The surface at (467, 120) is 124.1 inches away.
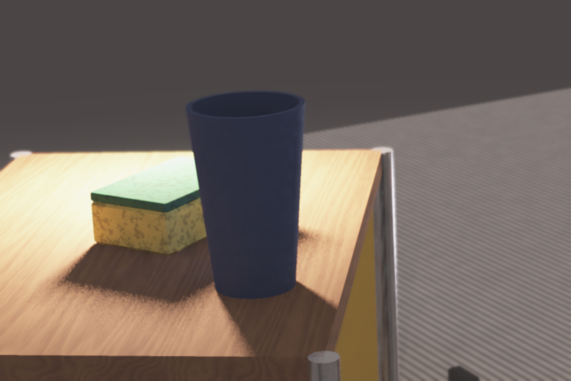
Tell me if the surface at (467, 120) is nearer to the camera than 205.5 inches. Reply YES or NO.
YES.
